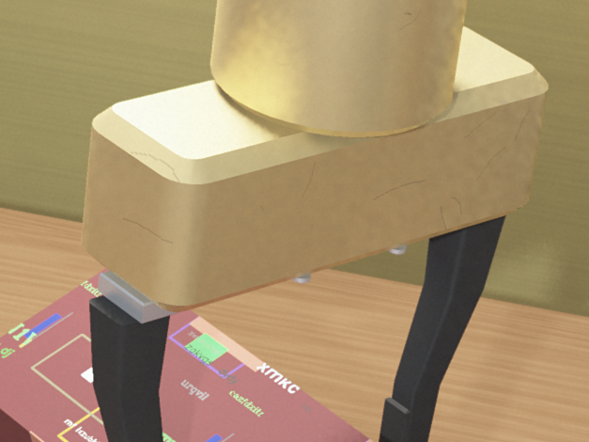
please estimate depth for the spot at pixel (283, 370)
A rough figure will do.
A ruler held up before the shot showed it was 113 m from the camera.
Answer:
About 113 cm, going by the photo. Is 113 m a typo?
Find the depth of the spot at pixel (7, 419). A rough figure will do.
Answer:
87 cm
